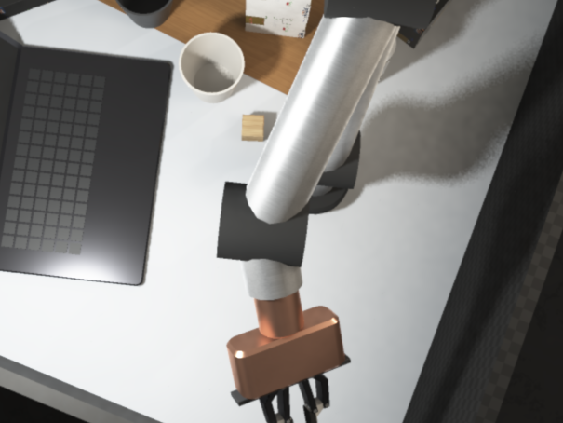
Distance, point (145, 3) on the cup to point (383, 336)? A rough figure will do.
60 cm
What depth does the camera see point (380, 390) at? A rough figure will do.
127 cm
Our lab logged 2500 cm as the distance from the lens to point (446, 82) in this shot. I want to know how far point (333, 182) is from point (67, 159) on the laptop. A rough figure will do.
40 cm
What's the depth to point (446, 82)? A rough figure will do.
I think there's been a mix-up: it looks like 135 cm, not 2500 cm.
